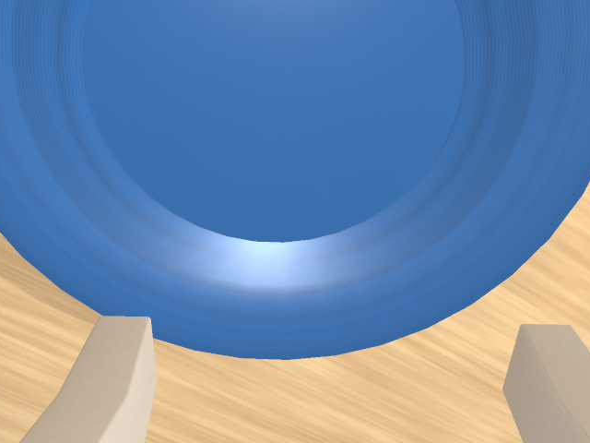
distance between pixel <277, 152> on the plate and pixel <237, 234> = 42 mm
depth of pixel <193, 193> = 262 mm
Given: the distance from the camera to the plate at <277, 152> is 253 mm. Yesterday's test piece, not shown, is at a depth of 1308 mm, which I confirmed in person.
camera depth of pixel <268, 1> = 223 mm
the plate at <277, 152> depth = 253 mm
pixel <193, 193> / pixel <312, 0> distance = 89 mm
